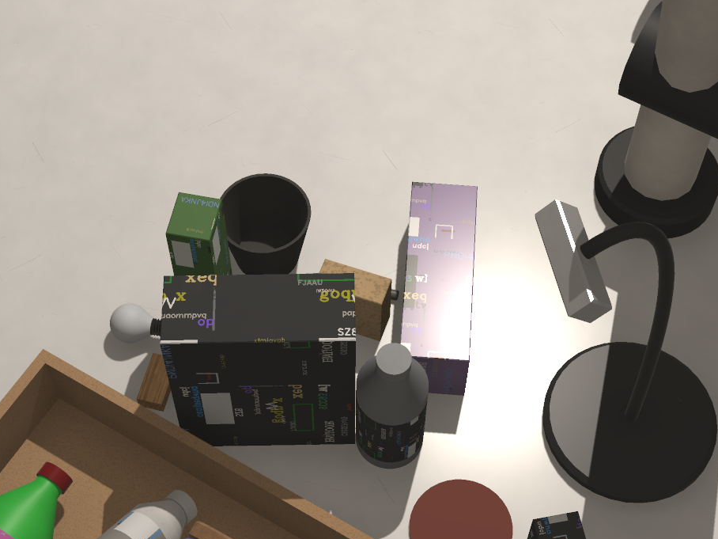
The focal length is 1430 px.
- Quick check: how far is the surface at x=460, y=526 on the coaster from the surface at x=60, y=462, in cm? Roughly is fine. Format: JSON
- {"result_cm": 37}
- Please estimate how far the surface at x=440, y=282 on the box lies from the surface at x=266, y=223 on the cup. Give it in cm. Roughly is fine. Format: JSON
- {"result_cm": 21}
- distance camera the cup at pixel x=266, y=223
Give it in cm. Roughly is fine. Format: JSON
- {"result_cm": 145}
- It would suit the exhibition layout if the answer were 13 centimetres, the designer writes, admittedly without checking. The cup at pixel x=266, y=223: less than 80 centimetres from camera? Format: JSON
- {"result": false}
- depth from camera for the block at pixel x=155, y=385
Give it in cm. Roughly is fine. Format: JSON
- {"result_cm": 135}
